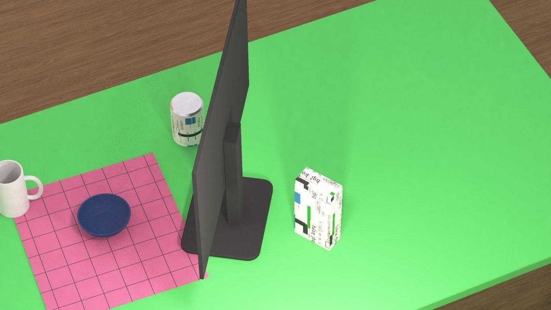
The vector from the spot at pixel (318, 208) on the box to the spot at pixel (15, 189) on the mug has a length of 0.64 metres.
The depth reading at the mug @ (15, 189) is 3.27 metres.
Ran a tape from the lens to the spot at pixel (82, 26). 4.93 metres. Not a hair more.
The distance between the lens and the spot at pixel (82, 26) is 4.93 metres.
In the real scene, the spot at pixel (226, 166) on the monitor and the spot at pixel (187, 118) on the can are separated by 0.27 metres, point to point.
